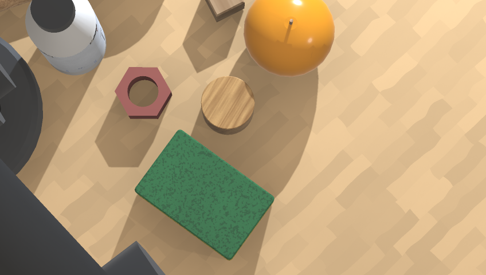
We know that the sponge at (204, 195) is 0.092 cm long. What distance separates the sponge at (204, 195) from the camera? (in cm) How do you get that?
0.092 cm can't be right, so I'll go by the picture.
True size: about 9.2 cm
Edge pixels: (155, 159), (253, 230)
Size in the image = sqrt((253 - 155)^2 + (230 - 159)^2) = 121 px
Focal length: about 1360 px
Distance = focal length * true size / size in the image = 1360 * 9.2 / 121 = 103.4 cm
